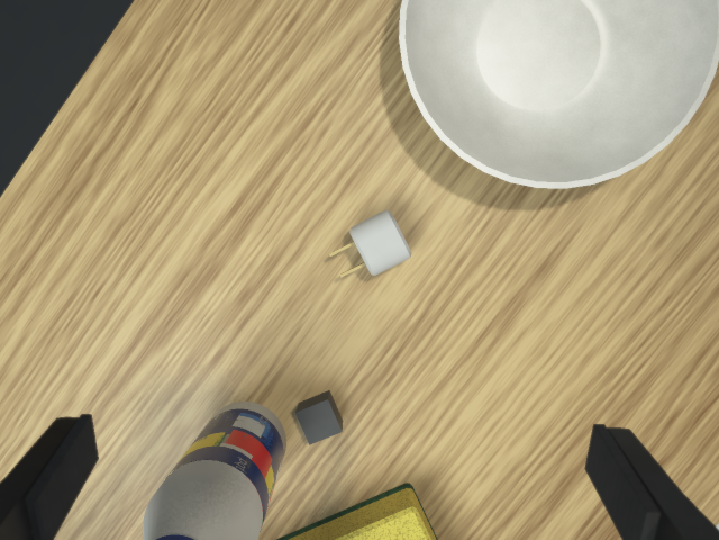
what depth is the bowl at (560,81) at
0.345 meters
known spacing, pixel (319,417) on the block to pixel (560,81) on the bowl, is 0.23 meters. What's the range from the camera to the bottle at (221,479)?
0.262 meters
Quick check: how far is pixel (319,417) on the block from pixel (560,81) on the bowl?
0.23 meters
